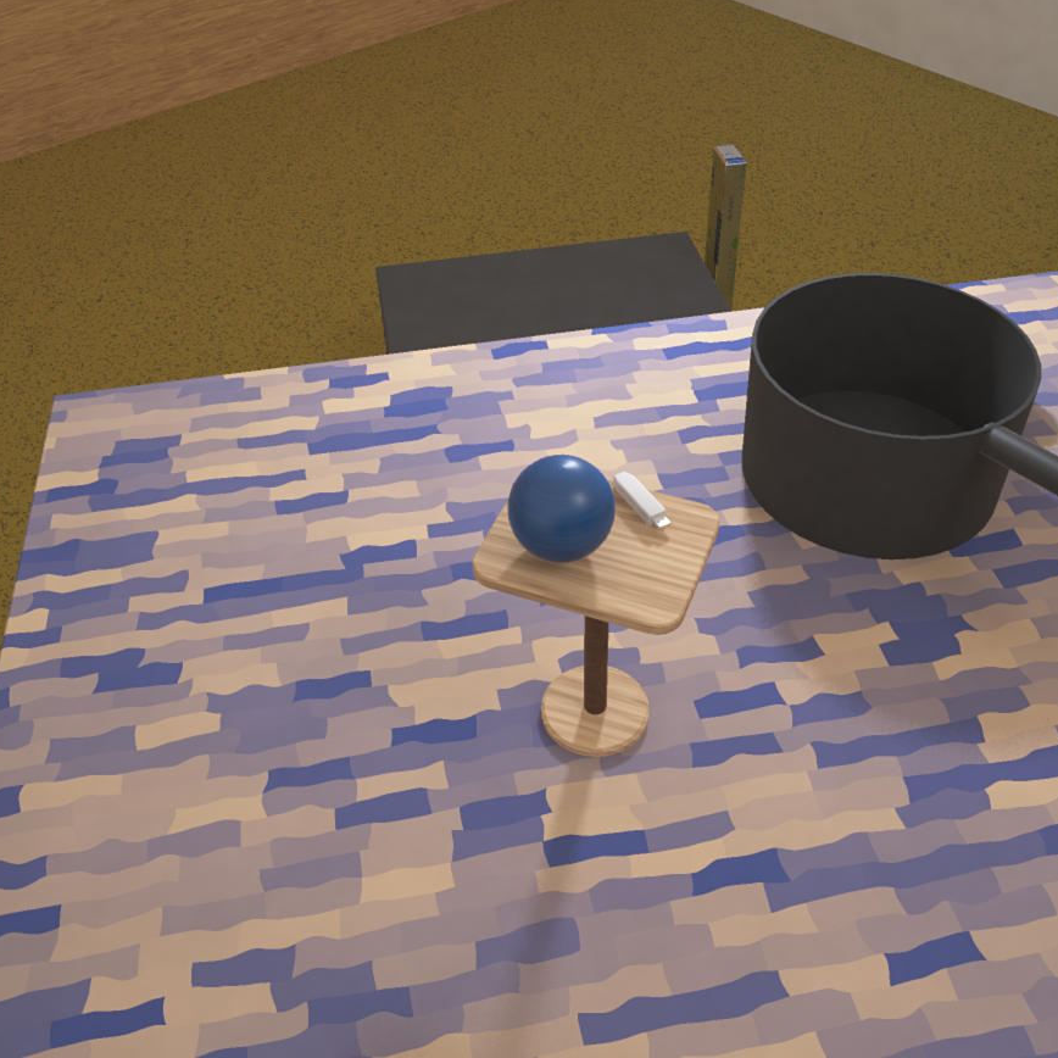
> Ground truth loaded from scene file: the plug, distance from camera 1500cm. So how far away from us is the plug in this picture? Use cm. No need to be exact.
1500cm can't be right. It looks like about 65cm.
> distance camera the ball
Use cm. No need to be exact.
59cm
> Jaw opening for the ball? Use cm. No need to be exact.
5cm
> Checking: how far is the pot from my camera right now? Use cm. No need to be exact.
96cm
